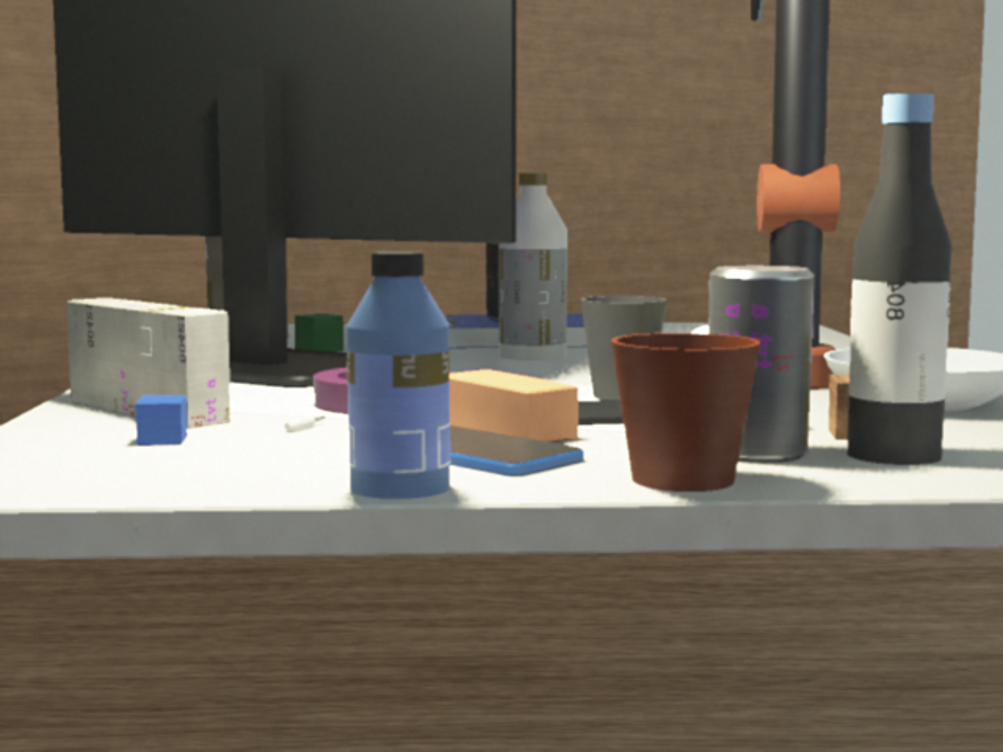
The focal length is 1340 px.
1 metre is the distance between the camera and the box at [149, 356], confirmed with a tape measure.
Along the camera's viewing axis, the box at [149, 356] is 1 metre out.
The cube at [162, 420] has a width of 0.03 metres.
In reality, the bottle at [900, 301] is 0.06 metres wide.
